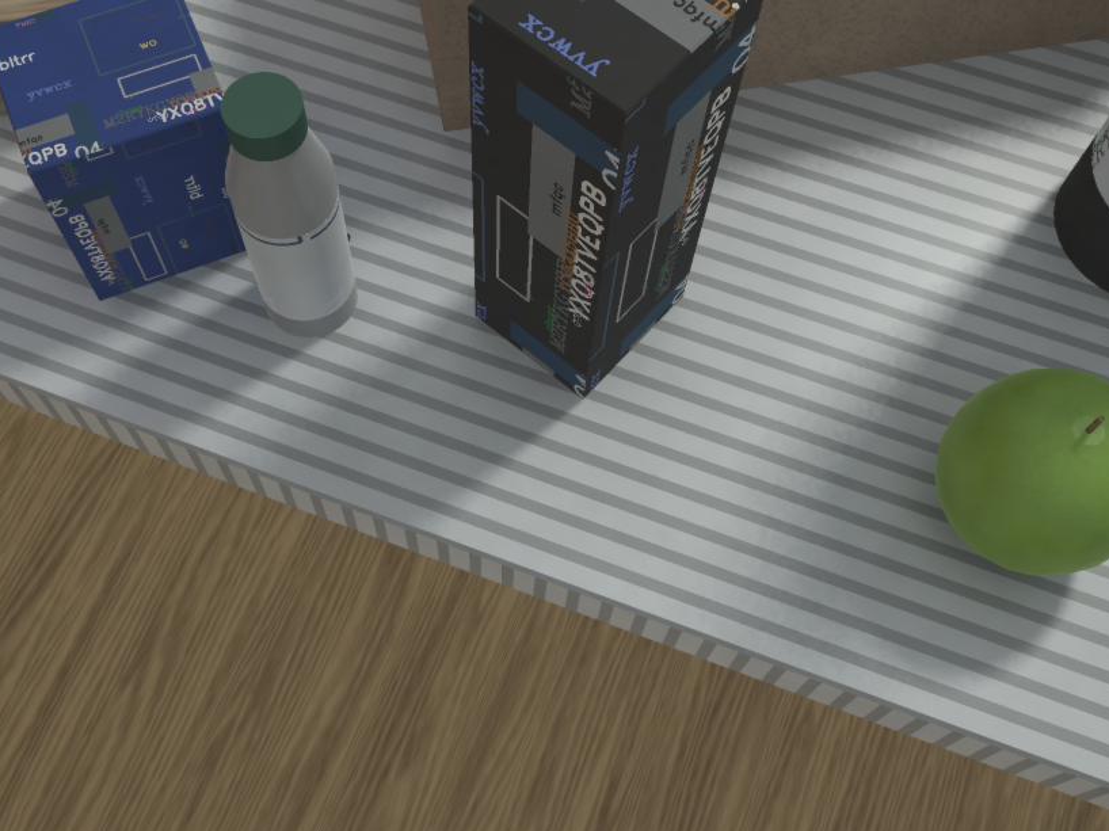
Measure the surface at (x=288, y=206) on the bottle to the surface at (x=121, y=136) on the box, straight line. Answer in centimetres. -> 7.6
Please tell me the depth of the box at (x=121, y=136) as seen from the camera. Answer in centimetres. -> 48.3
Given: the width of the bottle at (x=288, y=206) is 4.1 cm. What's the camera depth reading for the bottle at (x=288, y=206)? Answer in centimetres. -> 47.3
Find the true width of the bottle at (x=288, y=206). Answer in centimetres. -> 4.1
